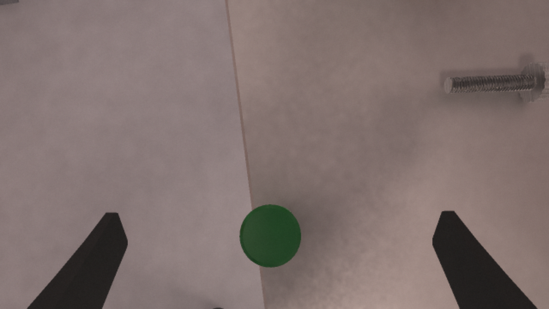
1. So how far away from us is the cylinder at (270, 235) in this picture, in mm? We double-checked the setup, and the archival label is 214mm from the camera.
About 128mm from the camera.
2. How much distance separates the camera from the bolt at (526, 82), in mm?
About 206mm.
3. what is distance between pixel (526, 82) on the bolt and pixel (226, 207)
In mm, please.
Approximately 952mm.
